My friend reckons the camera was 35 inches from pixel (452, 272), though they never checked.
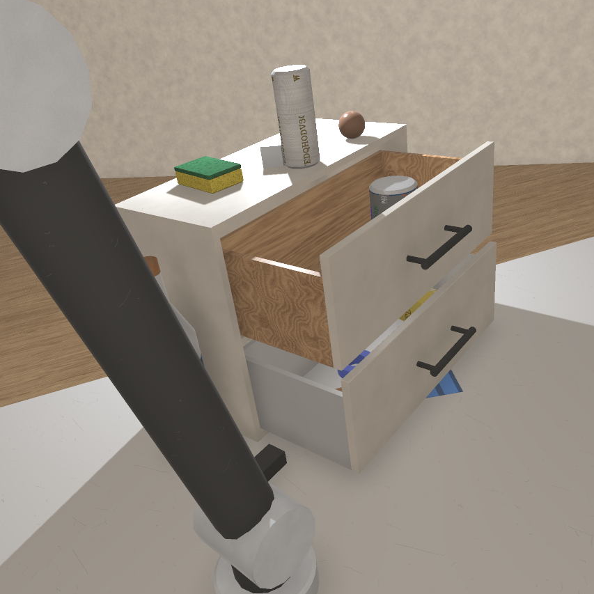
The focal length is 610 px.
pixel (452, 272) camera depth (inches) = 42
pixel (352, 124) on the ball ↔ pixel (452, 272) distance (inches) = 12.3
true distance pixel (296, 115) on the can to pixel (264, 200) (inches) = 5.5
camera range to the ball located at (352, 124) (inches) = 37.8
